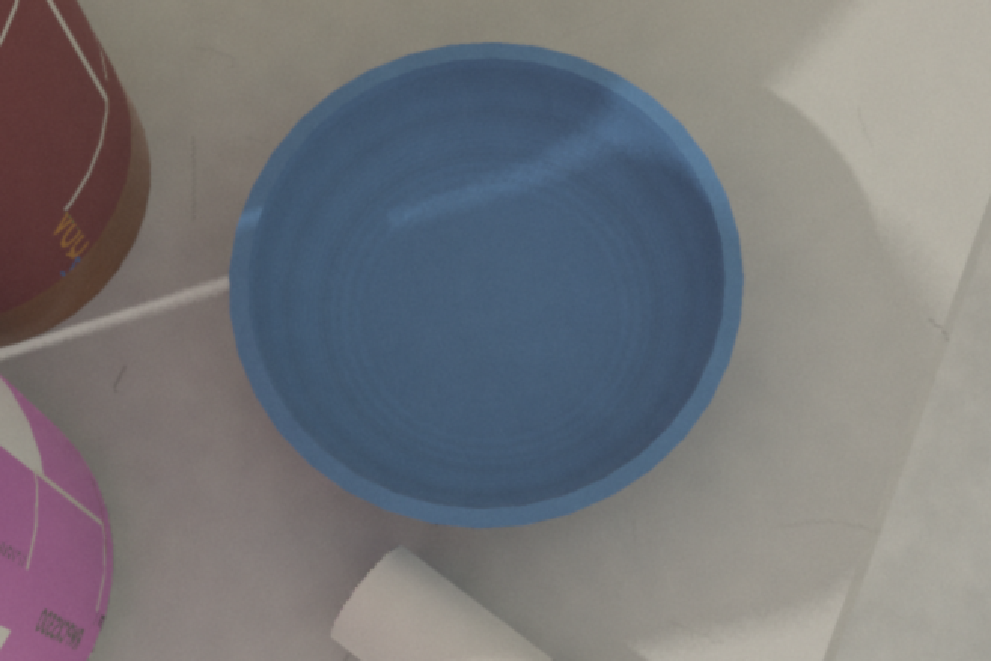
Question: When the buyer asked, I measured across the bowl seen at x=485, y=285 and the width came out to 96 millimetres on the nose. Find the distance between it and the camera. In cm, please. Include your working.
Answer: True size ≈ 9.6 cm (given)
Edge pixels: (229, 285), (743, 285)
Apparent size = 743 - 229 = 514 px
Focal length ≈ 1750 px
Depth = focal length × true size / apparent size = 1750 × 9.6 / 514 = 32.7 cm
